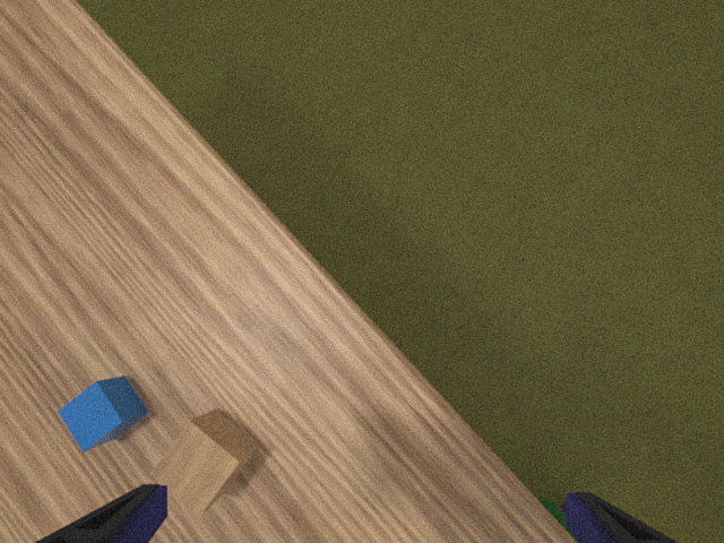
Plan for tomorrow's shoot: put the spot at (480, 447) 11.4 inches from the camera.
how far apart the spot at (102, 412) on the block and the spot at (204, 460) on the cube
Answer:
roughly 2.3 inches
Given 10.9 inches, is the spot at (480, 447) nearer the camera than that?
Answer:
yes
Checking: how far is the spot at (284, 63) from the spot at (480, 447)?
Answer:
roughly 47.4 inches
